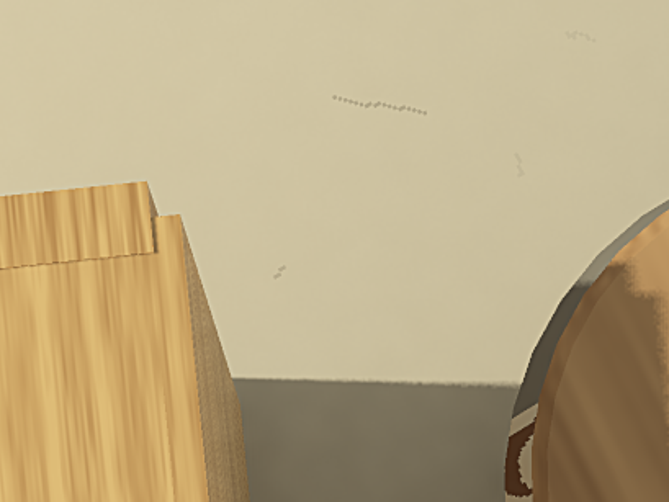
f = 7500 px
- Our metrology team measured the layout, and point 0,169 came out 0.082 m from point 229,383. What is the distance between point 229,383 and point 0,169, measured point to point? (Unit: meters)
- 0.082 m
